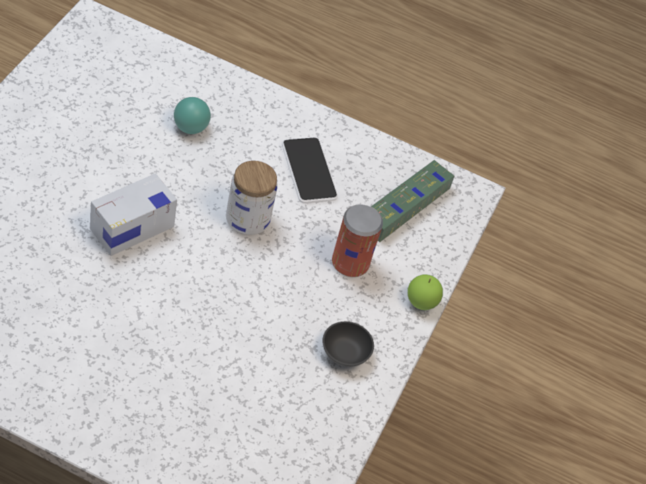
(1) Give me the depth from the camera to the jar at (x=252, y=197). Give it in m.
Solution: 2.11
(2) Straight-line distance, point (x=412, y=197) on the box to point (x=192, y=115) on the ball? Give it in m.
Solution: 0.41
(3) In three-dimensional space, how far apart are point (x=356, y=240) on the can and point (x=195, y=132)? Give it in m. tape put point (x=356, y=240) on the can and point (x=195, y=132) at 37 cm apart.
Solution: 0.37
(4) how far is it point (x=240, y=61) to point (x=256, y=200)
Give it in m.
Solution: 1.33
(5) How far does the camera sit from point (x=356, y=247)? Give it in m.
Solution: 1.97
